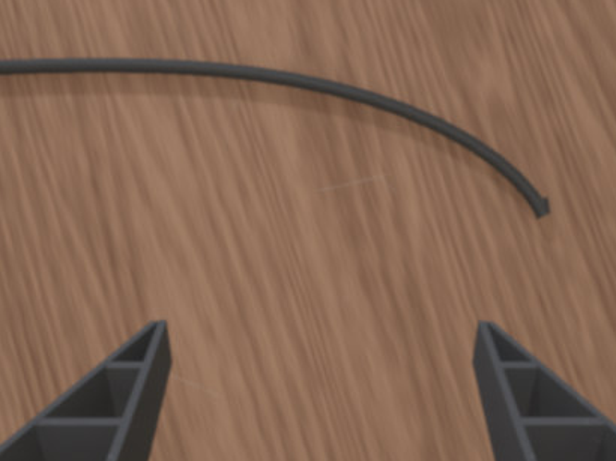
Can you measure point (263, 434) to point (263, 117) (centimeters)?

14.4cm

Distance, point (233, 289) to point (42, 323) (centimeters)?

8.5cm

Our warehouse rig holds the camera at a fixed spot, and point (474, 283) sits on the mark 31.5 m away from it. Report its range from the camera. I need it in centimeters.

Roughly 31.5cm. The 31.5 m figure must have the wrong number or unit.

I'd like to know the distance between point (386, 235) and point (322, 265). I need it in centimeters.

3.3cm

